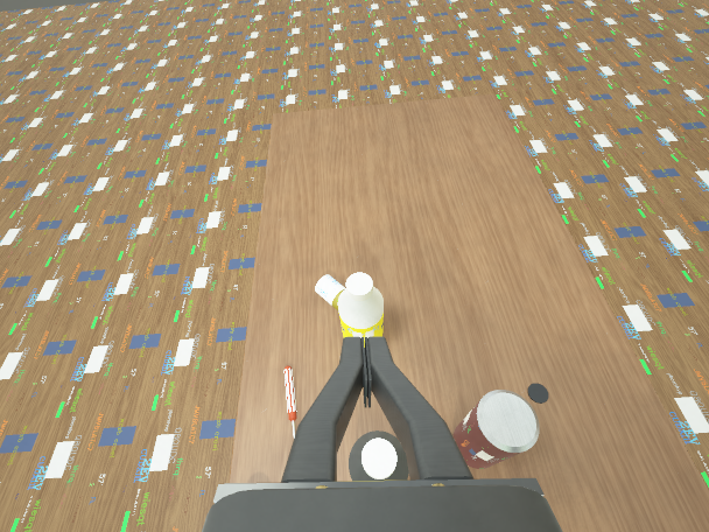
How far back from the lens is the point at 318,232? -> 0.629 m
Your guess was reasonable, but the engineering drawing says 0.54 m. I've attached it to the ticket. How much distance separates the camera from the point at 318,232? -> 0.54 m
